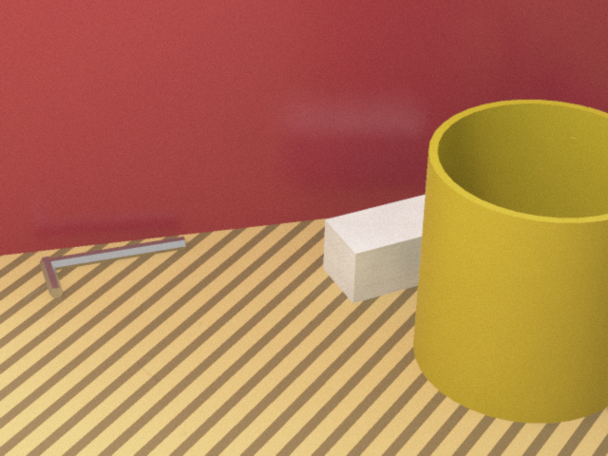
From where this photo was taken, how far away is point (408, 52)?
23.9 inches
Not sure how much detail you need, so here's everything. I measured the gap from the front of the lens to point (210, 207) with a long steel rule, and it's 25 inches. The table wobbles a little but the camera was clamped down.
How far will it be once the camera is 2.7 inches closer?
22.3 inches
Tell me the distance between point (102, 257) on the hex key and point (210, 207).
2 inches
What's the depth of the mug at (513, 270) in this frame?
20.1 inches
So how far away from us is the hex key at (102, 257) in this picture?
24.3 inches
